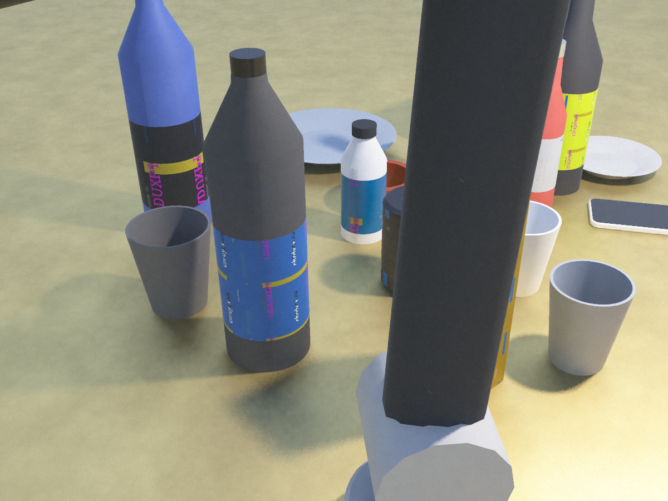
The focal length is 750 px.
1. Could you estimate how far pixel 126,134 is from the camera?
125.2 cm
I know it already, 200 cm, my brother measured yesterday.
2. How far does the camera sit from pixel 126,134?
200 cm
